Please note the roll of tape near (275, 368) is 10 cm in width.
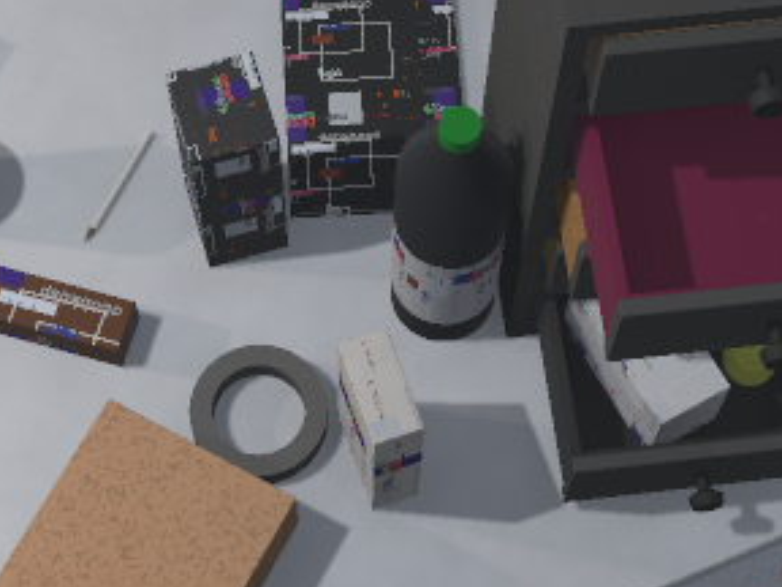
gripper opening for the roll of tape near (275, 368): 10 cm
